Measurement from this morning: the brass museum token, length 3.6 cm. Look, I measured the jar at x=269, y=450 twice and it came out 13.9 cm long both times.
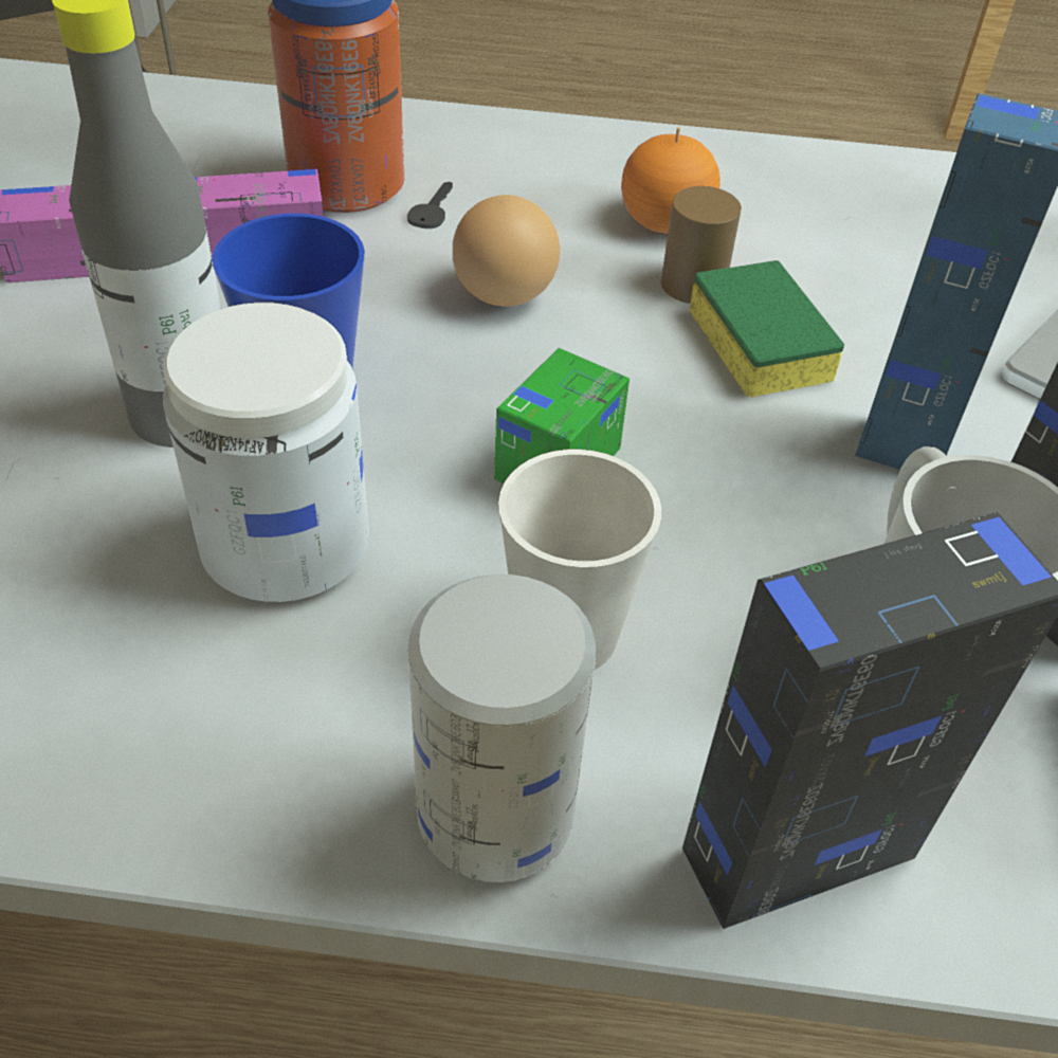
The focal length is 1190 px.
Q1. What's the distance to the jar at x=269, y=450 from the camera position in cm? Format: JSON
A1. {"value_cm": 49.8}

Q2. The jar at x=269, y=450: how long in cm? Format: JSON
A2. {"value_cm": 13.9}

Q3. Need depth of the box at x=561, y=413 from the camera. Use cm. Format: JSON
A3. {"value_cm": 60}

